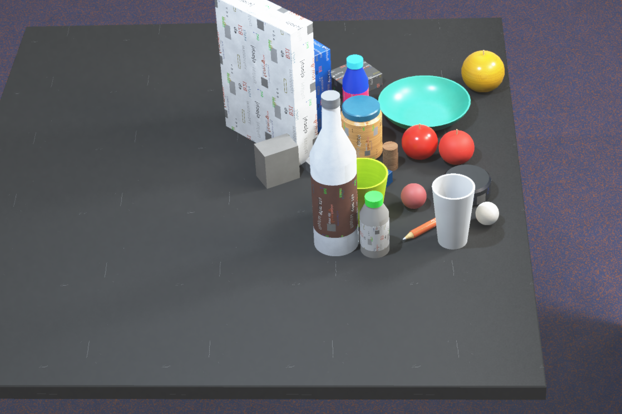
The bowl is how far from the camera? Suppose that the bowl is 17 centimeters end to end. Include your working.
Real size ≈ 17.0 cm (as stated)
Opposite edges: (378, 100), (470, 105)
Size in pixels = √((470 - 378)² + (105 - 100)²) = 92 px
Focal length ≈ 1520 px
Depth = focal length × real size / size in pixels = 1520 × 17.0 / 92 = 280.9 cm
